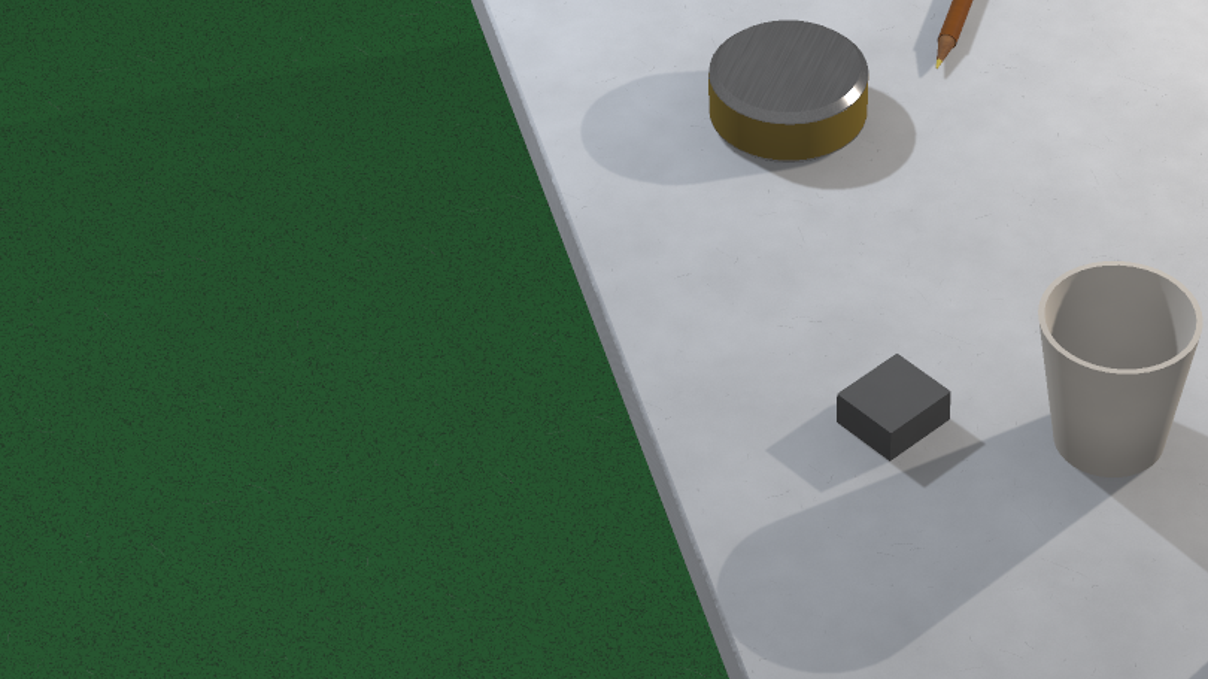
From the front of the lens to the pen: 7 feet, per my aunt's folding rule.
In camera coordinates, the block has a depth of 6 feet.
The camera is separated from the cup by 6 feet.
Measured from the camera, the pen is 7 feet away.
